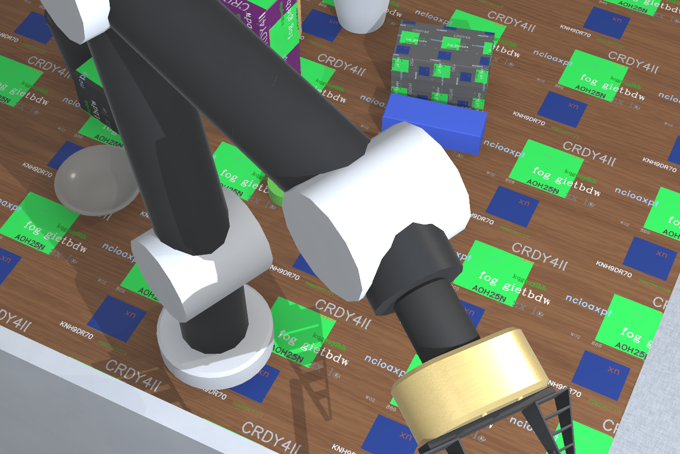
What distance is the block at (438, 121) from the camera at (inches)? 58.7
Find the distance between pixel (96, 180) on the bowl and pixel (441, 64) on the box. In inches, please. 17.6
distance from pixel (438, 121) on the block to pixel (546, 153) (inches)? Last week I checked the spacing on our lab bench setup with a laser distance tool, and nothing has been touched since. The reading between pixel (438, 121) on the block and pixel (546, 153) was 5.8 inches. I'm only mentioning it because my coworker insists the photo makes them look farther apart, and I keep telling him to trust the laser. 5.8
